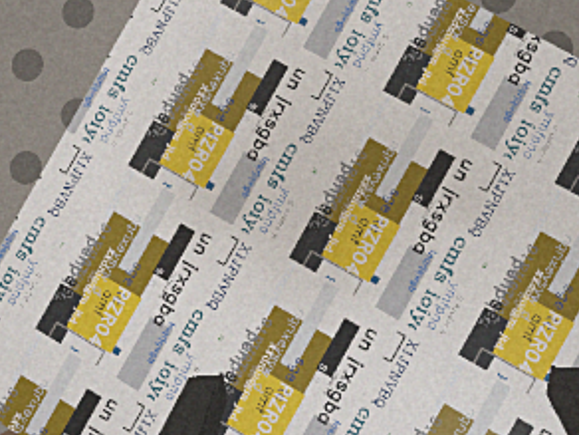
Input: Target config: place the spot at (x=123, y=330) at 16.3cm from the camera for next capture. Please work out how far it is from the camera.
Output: 19.9cm
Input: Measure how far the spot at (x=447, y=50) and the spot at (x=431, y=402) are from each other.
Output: 12.1cm
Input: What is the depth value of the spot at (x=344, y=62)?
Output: 19.3cm
